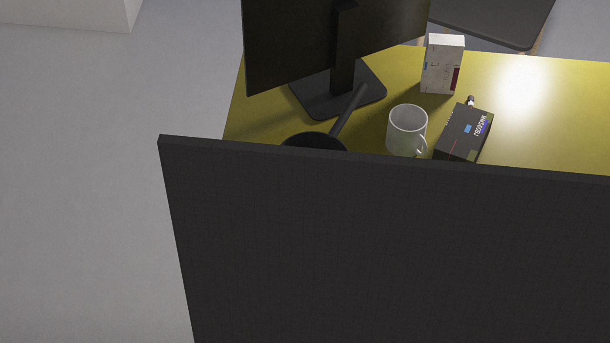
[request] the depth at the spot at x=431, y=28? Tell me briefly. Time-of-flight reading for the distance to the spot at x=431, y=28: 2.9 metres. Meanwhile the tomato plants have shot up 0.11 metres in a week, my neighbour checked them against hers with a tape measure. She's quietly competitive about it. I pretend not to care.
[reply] Based on your figure, 2.9 metres.
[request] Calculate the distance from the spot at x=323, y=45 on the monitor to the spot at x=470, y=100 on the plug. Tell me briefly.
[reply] It comes to 0.33 metres.
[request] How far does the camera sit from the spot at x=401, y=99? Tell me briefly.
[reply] 1.64 metres from the camera.
